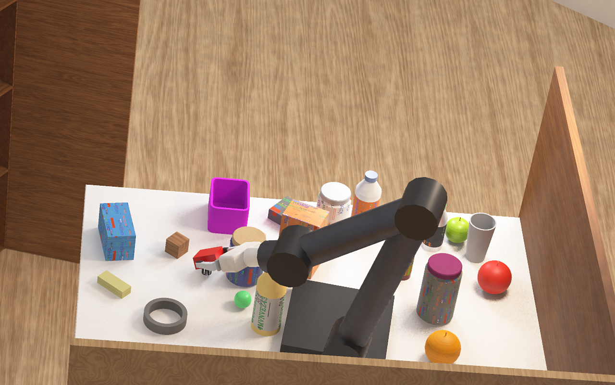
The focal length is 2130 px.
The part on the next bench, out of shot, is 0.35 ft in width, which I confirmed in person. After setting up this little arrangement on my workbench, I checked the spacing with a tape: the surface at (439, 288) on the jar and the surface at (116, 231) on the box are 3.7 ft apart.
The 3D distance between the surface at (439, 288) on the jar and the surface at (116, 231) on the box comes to 3.7 ft.
